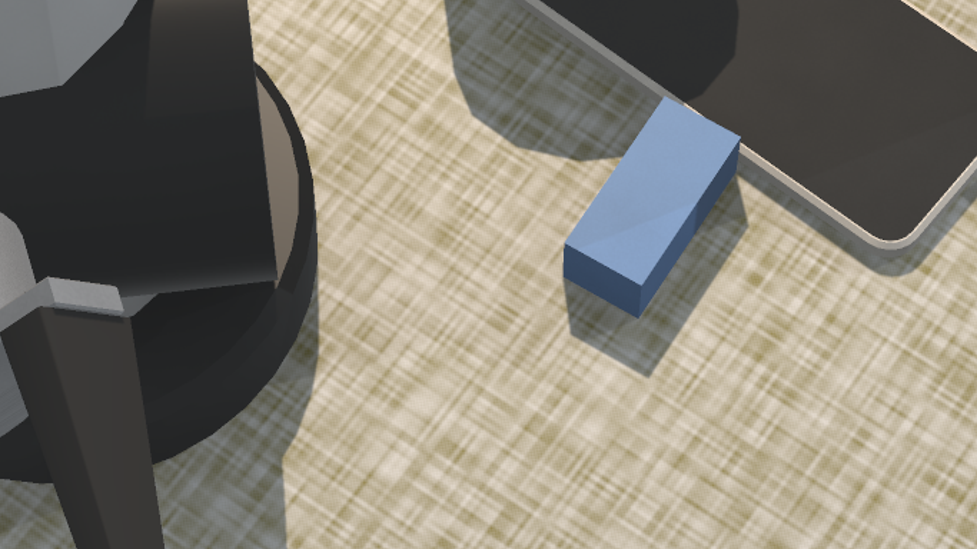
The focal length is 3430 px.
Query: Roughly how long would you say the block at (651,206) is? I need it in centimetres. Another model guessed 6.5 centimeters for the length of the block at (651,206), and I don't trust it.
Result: 5.9 centimeters
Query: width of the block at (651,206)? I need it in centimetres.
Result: 2.8 centimeters
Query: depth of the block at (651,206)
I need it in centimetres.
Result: 95.8 centimeters
